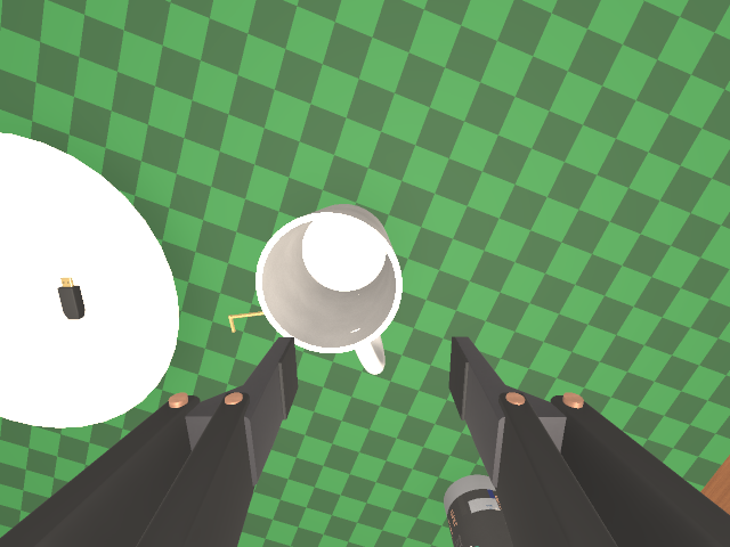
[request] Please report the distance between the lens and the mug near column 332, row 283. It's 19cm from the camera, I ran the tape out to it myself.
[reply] 19cm
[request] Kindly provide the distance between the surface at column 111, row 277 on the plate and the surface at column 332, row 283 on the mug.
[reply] 13cm
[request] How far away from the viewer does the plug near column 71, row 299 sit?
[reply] 19cm
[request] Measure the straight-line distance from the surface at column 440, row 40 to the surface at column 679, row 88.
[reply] 12cm
